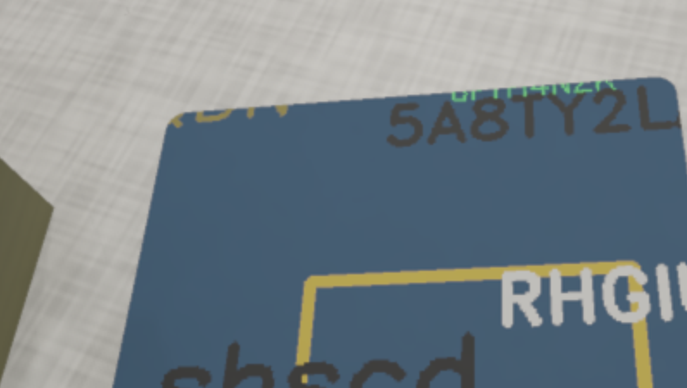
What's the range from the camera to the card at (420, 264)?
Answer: 145 mm
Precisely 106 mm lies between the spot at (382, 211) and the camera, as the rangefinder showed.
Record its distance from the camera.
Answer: 106 mm
